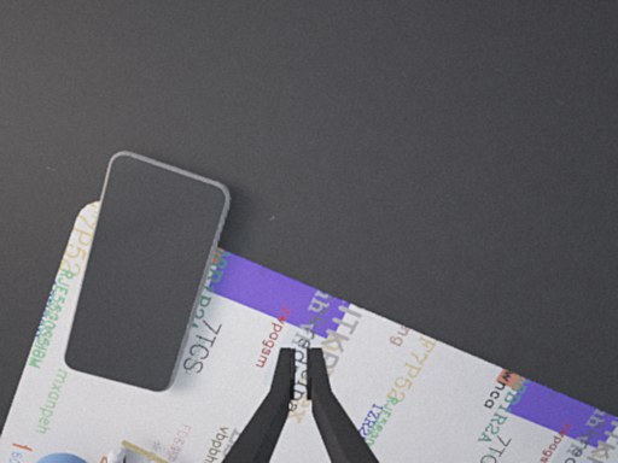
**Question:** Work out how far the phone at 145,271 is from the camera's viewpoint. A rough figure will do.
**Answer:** The camera is 19 cm from the phone at 145,271.

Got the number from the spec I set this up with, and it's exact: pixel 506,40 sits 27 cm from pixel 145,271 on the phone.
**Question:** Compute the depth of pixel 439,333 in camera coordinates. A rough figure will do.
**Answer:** That's 23 cm.

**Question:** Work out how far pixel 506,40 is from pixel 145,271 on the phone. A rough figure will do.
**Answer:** According to the information above, 27 cm.

